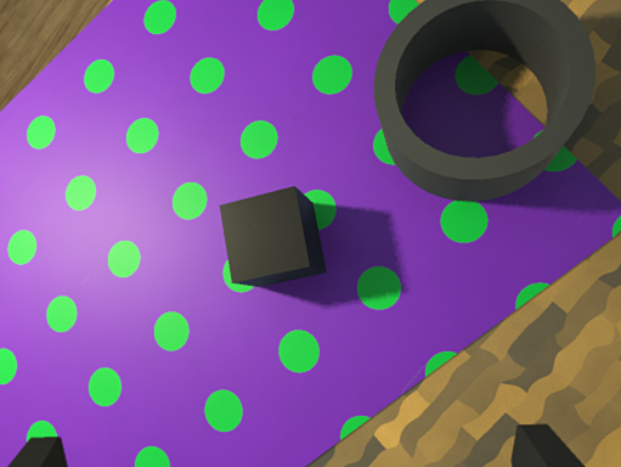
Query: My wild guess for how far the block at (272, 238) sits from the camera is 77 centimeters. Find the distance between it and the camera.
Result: 26.4 centimeters
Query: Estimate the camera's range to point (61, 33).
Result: 117 centimeters
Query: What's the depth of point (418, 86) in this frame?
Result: 30.2 centimeters
